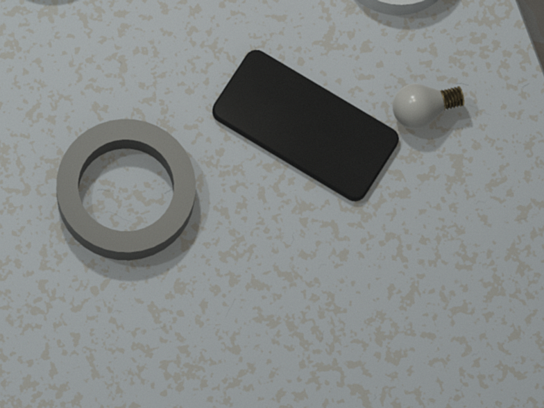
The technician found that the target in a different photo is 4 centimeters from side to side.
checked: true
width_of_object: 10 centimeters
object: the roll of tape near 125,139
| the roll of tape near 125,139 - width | 10 centimeters |
